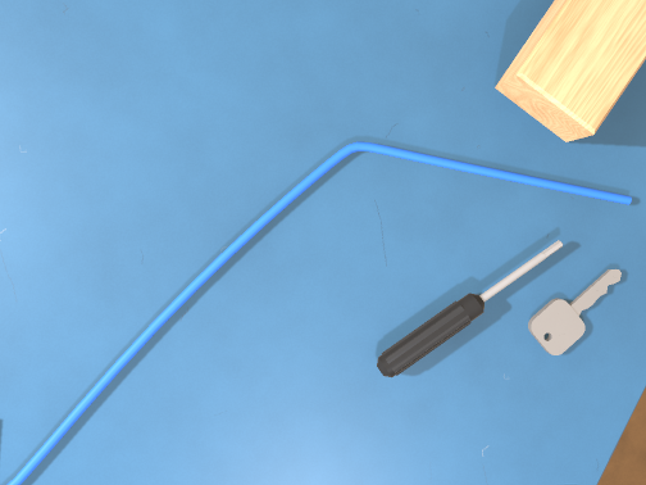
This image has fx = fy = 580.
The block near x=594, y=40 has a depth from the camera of 24 centimetres.
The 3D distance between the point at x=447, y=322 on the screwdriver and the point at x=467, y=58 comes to 12 centimetres.
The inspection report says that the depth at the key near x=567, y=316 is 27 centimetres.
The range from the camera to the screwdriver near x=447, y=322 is 25.9 centimetres.
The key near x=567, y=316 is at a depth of 27 centimetres.
